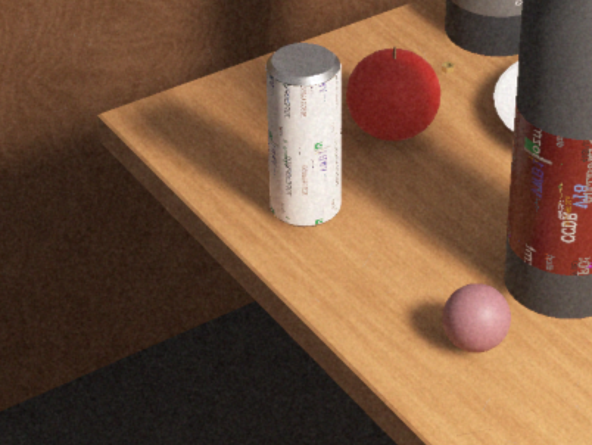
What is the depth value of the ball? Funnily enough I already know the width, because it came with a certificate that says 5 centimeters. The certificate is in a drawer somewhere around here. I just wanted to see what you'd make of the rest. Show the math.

Real size ~ 5.0 cm (given)
Edge pixels: (452, 294), (500, 342)
Apparent size = sqrt((500 - 452)**2 + (342 - 294)**2) = 68 px
Focal length ~ 1830 px
Distance from the camera = focal length * real size / apparent size = 1830 * 5.0 / 68 = 134.6 cm
